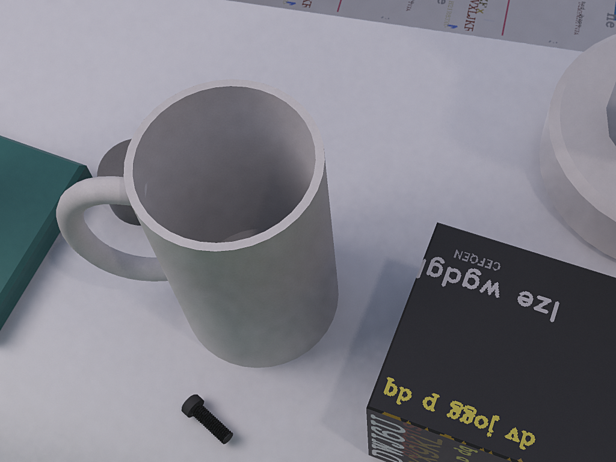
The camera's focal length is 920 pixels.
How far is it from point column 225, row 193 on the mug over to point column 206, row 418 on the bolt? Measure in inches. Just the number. 3.6
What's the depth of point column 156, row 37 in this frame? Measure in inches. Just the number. 18.7
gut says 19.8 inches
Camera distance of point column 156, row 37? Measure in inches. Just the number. 18.7
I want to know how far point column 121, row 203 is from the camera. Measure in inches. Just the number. 12.8
